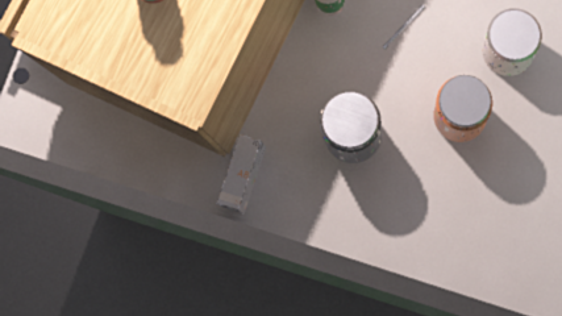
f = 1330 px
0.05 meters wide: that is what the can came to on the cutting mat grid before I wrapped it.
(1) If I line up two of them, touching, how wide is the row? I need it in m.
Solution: 0.1 meters
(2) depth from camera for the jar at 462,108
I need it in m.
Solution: 1.23 meters
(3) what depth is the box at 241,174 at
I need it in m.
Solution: 1.26 meters
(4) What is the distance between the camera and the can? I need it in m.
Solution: 1.26 meters
